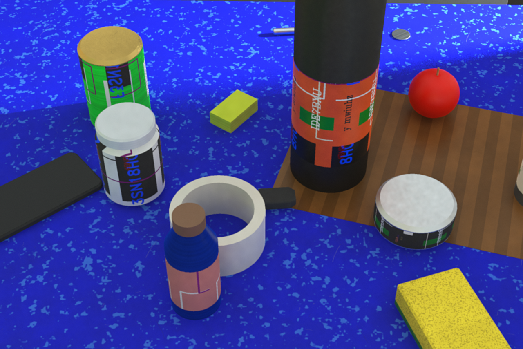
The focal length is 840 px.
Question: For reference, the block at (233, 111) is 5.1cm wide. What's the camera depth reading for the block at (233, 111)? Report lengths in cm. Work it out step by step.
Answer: True size ≈ 5.1 cm (from the question)
Edges: (224, 99), (243, 122)
Apparent size = √((243 − 224)² + (122 − 99)²) = 30 px
Depth = focal length × true size / apparent size = 840 × 5.1 / 30 = 142.8 cm
